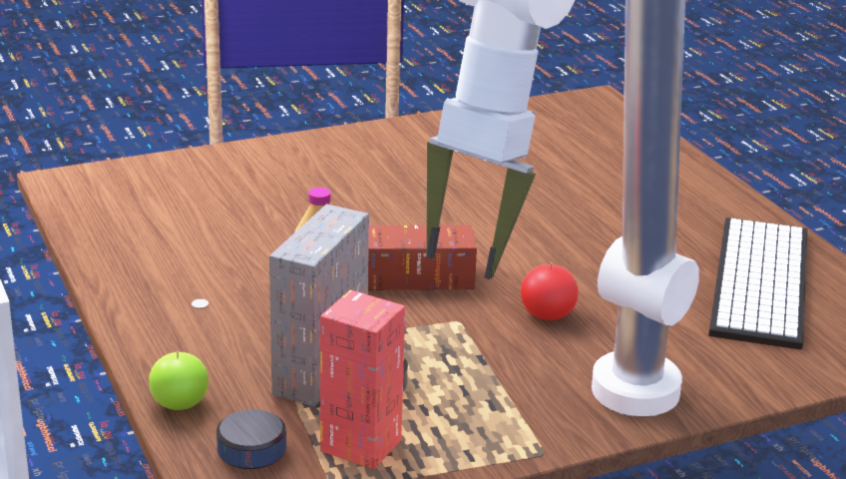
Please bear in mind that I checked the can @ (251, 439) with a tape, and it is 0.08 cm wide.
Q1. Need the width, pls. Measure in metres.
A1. About 0.08m, going by the photo. Is 0.08 cm a typo?

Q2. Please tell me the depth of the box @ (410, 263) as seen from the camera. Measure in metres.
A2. roughly 2.24m

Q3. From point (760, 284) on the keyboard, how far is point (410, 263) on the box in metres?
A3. roughly 0.52m

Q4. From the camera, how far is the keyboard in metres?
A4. roughly 2.28m

